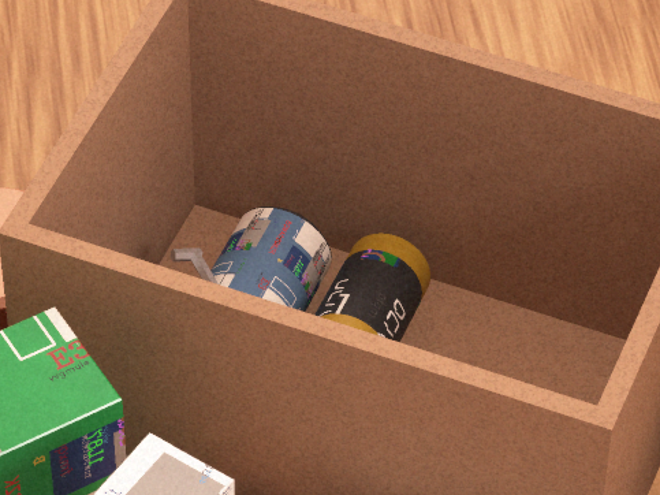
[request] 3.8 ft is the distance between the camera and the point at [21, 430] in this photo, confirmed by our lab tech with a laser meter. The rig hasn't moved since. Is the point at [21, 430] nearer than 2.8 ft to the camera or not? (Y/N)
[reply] N.
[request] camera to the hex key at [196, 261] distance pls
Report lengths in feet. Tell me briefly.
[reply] The camera is 4.4 ft from the hex key at [196, 261].
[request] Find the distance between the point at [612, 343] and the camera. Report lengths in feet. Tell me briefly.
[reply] Depth: 4.5 ft.
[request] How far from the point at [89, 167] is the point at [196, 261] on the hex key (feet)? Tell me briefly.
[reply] It comes to 0.3 ft.
